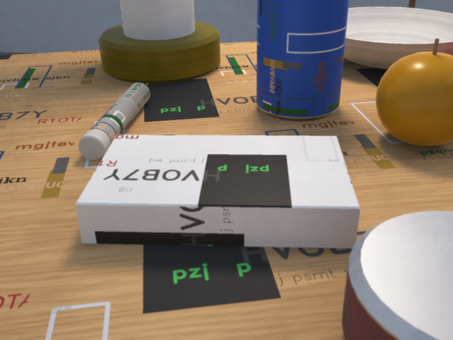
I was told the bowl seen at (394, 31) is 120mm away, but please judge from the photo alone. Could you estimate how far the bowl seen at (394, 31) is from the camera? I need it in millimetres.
568mm
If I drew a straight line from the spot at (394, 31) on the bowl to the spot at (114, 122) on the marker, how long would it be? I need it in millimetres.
366mm
